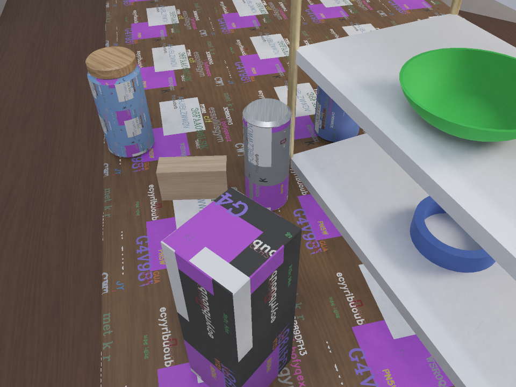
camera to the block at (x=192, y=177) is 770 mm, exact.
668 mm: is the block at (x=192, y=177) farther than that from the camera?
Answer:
Yes.
